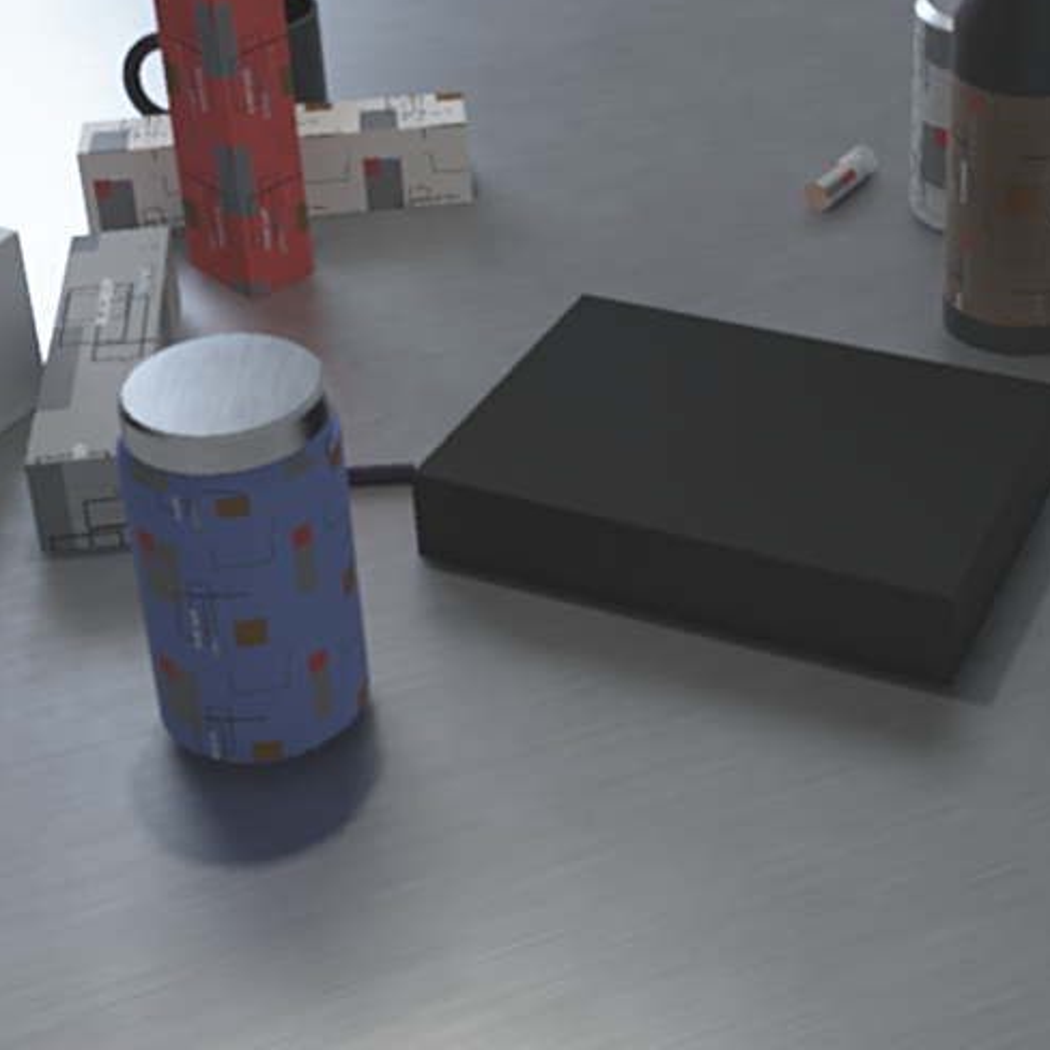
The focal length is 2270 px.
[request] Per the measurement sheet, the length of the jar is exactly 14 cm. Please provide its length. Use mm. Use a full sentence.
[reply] The longest visible dimension of the jar is 140 mm.
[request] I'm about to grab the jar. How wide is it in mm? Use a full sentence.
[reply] The width across the jar works out to 68 mm.
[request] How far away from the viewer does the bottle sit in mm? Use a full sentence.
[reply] The distance between the lens and the bottle is 916 mm.
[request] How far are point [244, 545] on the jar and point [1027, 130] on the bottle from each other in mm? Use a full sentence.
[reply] Point [244, 545] on the jar and point [1027, 130] on the bottle are 378 mm apart.
